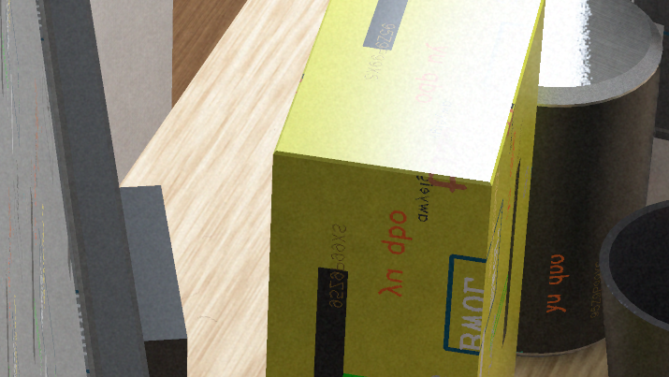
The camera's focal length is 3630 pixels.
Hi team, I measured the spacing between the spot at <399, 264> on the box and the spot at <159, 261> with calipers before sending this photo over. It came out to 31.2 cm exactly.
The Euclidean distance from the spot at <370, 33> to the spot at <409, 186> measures 9.4 cm.
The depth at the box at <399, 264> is 139 cm.
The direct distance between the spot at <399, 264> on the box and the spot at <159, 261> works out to 31.2 cm.
